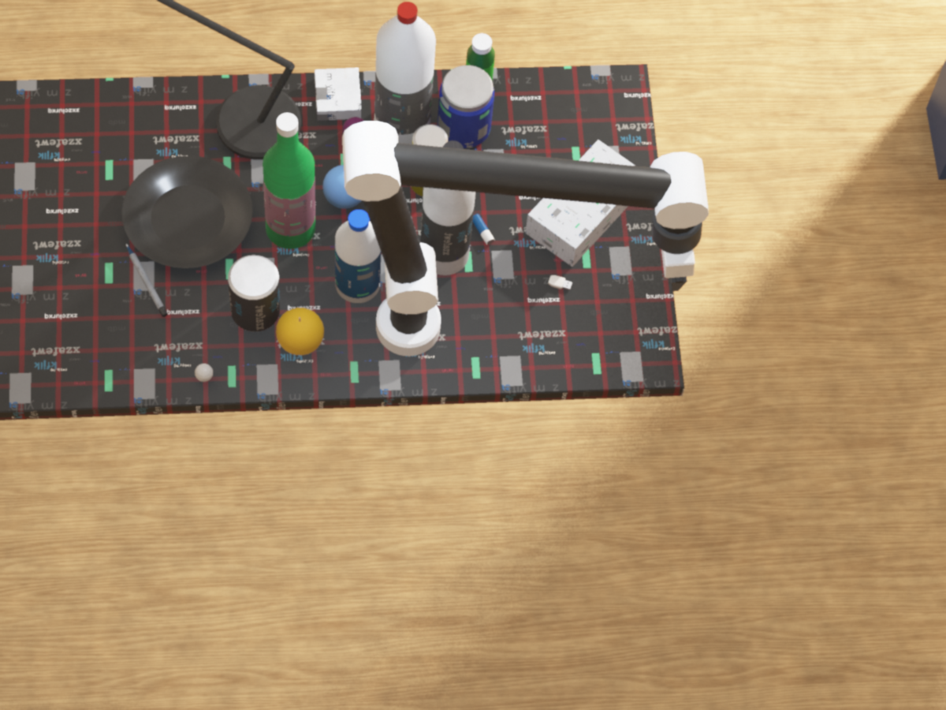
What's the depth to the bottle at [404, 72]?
Around 3.61 m.
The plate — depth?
Around 3.73 m.
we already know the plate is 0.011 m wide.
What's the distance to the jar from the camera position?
Around 3.7 m.
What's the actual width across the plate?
0.011 m can't be right. It looks like about 0.2 m.
